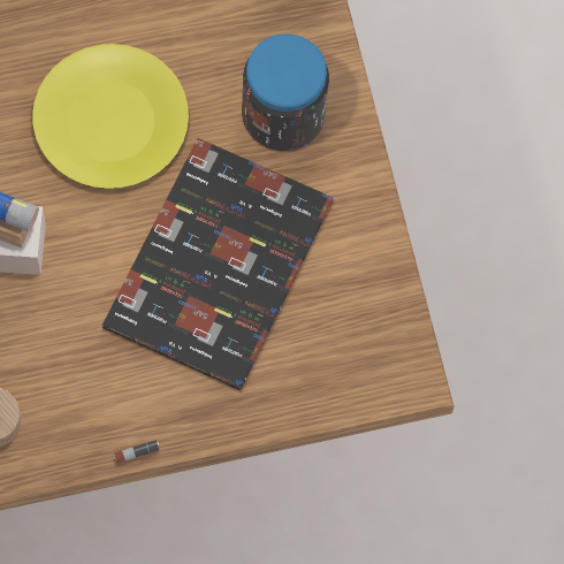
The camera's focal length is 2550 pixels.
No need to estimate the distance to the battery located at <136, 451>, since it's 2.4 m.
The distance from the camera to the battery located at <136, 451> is 2.4 m.
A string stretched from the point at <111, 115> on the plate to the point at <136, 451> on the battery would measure 0.34 m.
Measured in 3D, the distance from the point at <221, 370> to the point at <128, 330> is 0.1 m.
